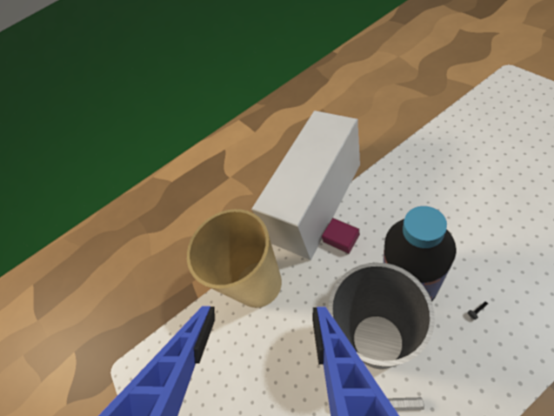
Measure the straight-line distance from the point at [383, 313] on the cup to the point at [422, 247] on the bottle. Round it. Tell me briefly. Just about 0.11 metres.
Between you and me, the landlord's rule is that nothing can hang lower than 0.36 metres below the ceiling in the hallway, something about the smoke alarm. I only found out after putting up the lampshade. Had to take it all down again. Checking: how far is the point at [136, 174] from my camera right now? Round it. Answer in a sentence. Its depth is about 1.71 metres.
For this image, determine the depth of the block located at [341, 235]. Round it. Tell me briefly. Close to 0.38 metres.
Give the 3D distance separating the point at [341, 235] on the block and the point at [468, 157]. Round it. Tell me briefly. Estimated: 0.2 metres.
